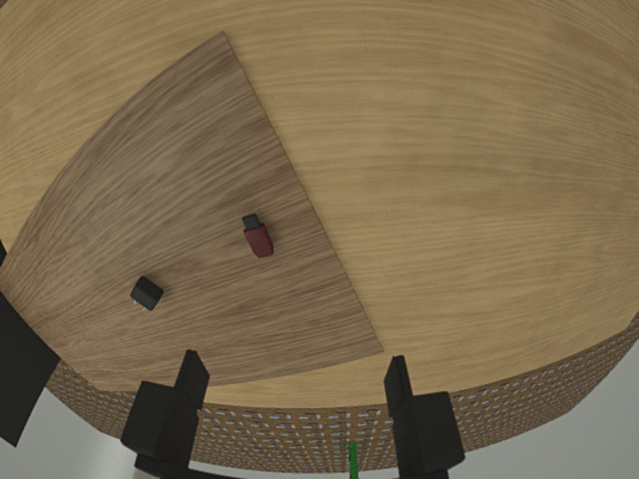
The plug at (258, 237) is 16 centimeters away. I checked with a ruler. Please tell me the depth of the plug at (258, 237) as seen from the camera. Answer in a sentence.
The range from the camera to the plug at (258, 237) is 16 centimeters.

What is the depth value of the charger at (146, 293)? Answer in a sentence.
Along the camera's viewing axis, the charger at (146, 293) is 18 centimeters out.

